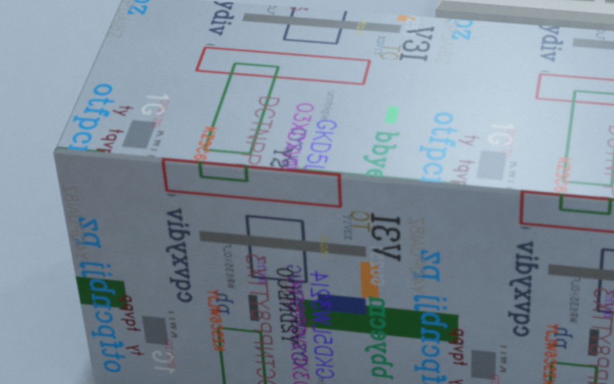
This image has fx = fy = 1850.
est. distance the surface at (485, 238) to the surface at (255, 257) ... 2 inches
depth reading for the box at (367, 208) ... 15.4 inches
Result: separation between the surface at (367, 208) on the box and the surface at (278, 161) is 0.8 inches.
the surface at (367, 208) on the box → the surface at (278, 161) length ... 0.8 inches
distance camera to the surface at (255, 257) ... 15.4 inches
